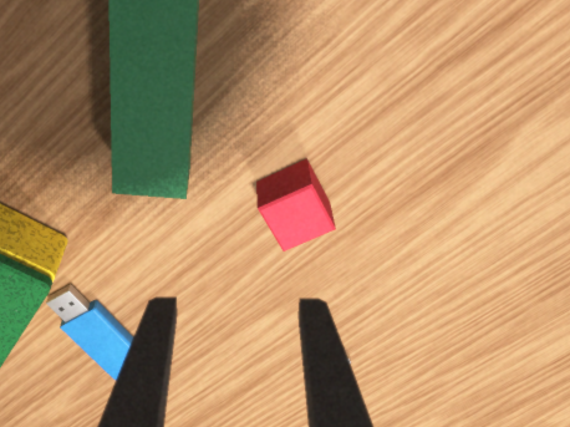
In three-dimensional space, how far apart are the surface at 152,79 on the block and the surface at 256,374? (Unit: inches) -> around 5.9 inches
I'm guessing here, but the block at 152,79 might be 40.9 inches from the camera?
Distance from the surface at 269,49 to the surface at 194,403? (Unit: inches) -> around 6.7 inches
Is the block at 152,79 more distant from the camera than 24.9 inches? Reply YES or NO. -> NO
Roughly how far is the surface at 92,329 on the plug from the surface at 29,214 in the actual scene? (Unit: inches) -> around 2.1 inches
